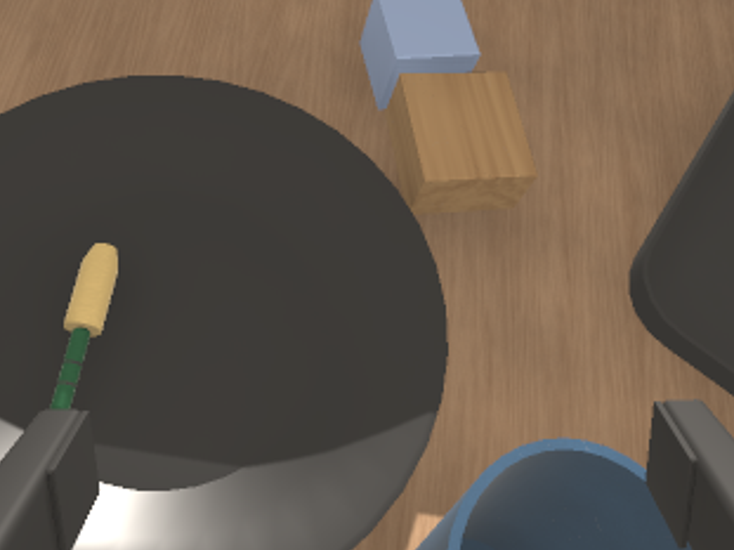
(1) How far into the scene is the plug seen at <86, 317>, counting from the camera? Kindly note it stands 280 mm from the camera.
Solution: 280 mm
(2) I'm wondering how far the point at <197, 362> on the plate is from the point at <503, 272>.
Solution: roughly 128 mm
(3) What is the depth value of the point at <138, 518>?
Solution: roughly 267 mm
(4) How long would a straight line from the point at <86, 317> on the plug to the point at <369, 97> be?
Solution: roughly 155 mm
